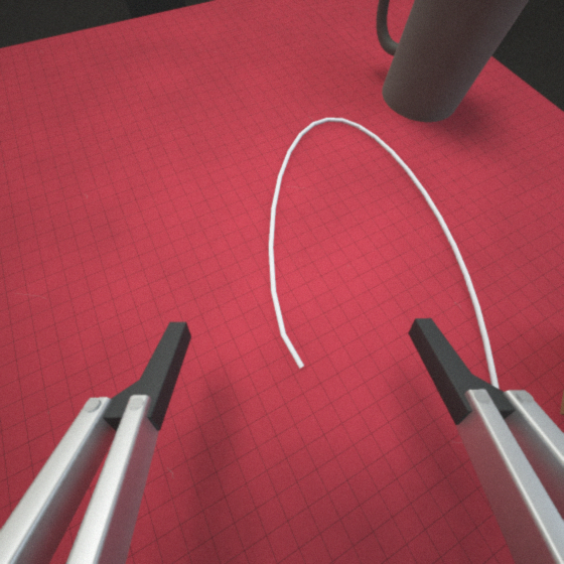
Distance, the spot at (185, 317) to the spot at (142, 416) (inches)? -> 3.7
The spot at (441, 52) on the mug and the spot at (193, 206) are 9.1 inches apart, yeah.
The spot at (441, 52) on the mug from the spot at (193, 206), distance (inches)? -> 9.1
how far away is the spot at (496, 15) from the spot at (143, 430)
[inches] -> 12.5
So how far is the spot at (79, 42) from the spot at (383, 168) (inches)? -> 14.1
